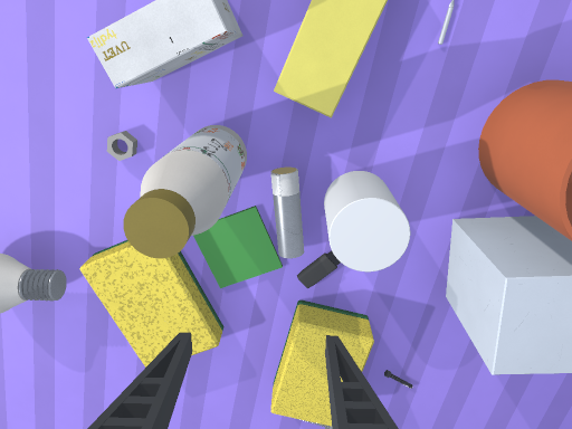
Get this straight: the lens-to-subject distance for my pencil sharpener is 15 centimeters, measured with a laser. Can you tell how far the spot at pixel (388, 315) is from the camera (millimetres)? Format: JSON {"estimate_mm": 379}
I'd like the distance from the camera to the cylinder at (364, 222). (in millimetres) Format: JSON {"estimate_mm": 276}
